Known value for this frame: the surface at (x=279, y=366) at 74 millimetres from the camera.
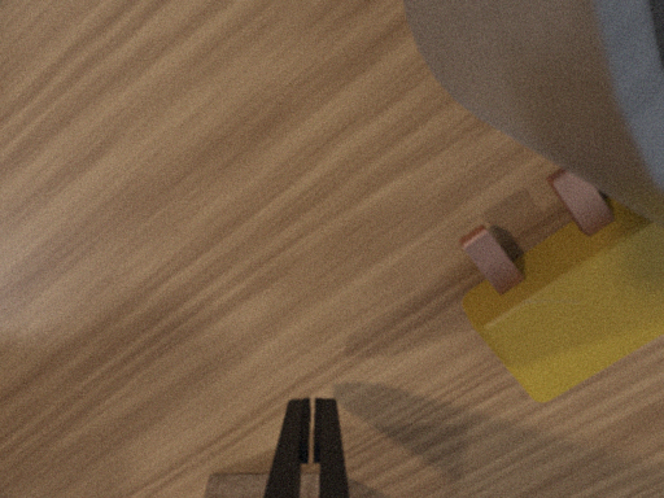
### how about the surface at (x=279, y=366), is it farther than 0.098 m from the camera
Nope

